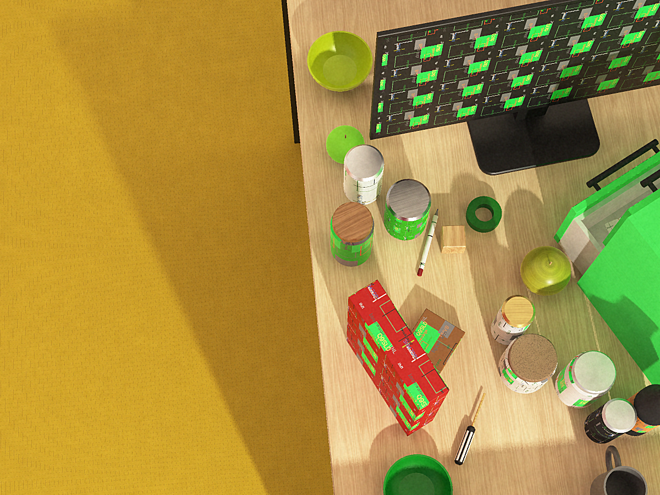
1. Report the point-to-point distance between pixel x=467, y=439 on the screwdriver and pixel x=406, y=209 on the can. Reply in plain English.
0.39 m or so.
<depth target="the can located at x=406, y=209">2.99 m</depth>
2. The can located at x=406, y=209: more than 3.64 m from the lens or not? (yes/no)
No
